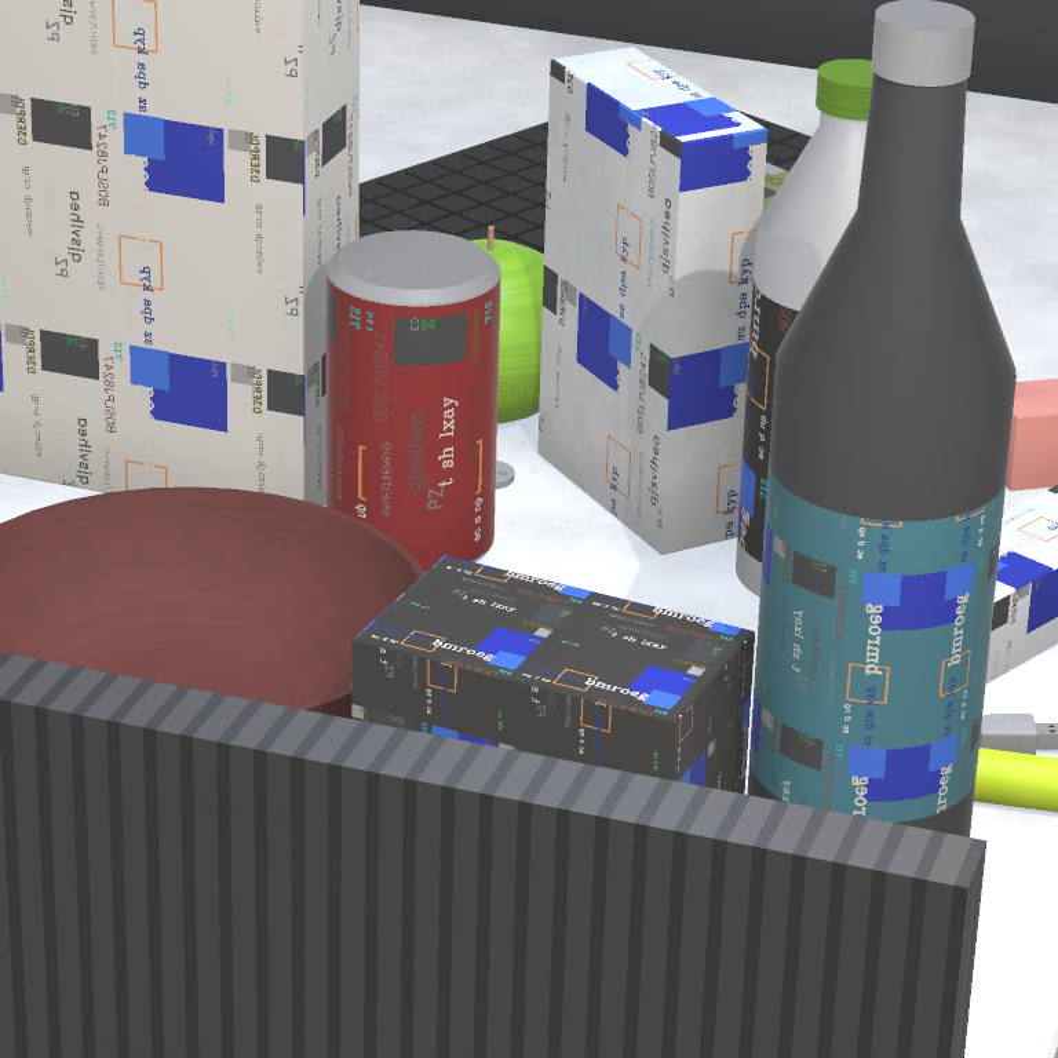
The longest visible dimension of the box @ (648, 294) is 7.4 inches.
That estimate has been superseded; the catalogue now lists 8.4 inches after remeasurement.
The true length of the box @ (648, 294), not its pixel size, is 8.4 inches.
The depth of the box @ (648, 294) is 59.4 inches.
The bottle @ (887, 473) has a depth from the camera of 47.4 inches.
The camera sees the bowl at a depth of 57.6 inches.
